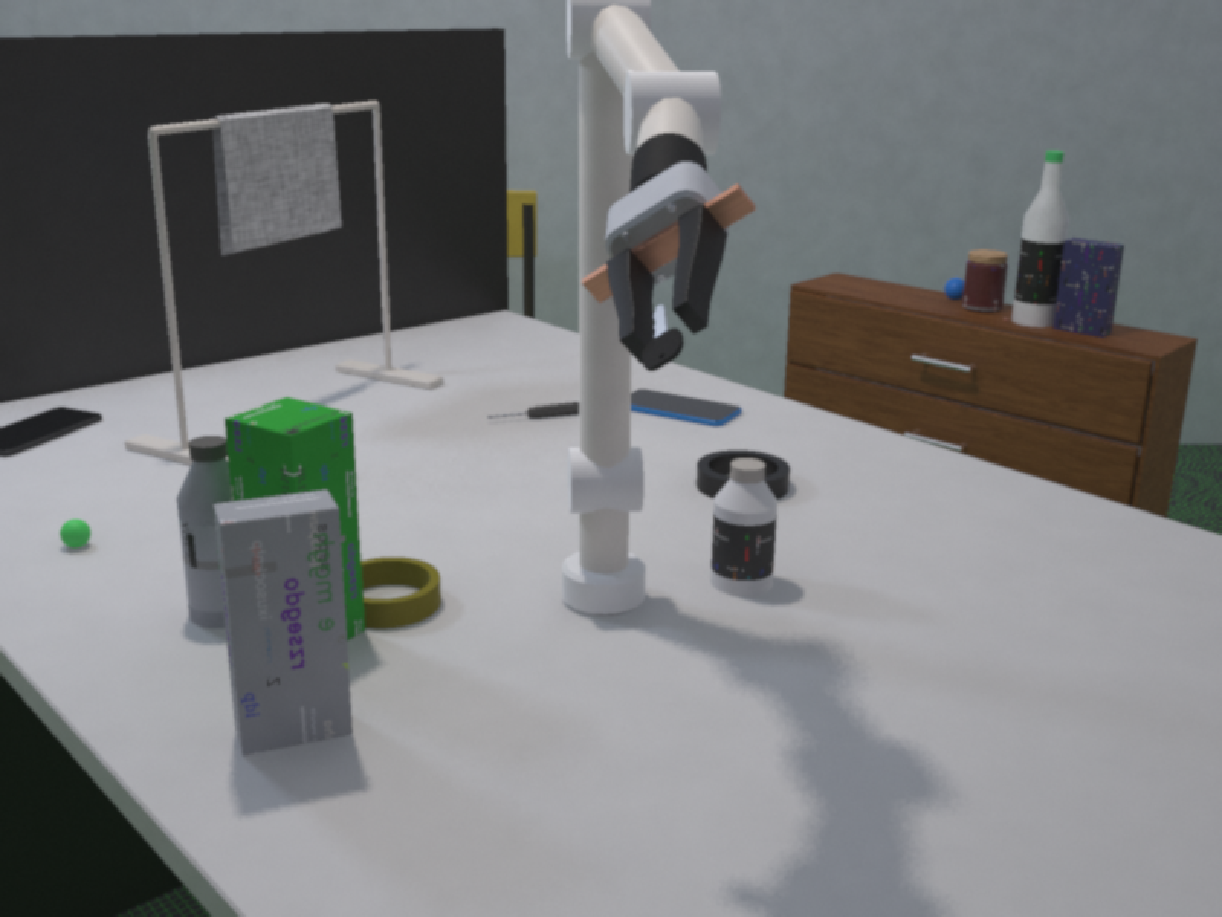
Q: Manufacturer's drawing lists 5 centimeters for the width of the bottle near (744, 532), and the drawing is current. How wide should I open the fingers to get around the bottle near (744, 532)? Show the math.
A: Real span = 5.0 cm (given)
There's nothing to calculate: the width is 5.0 cm.
